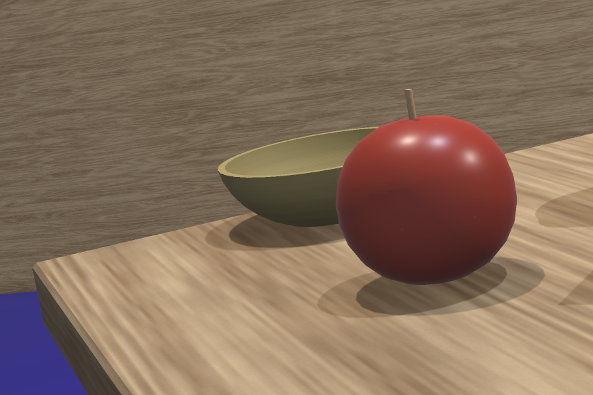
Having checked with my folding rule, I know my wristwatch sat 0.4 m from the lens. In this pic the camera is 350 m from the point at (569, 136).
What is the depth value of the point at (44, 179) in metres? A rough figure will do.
About 4.2 m
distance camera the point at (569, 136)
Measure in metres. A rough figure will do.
That 350 m doesn't fit this picture. I'd estimate 3.8 m.
